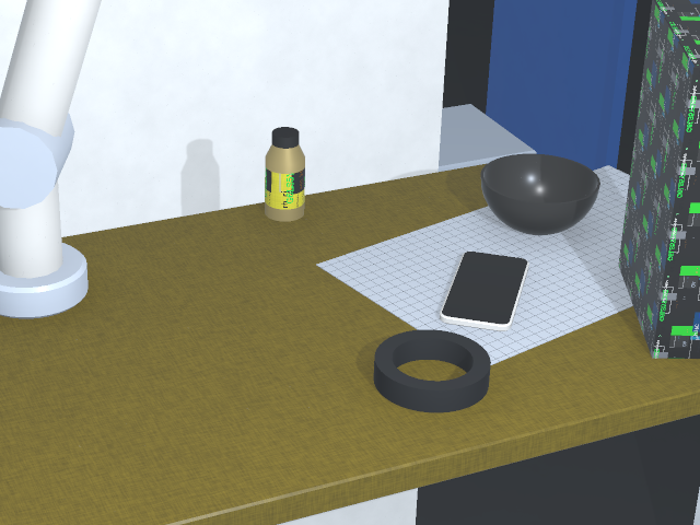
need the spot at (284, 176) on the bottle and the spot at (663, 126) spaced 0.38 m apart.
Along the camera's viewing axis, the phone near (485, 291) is 1.61 m out.
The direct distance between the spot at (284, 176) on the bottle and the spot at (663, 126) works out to 0.44 m.
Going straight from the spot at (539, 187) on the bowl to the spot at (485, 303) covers 0.26 m.
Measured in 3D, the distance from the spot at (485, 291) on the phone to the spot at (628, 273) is 0.15 m.
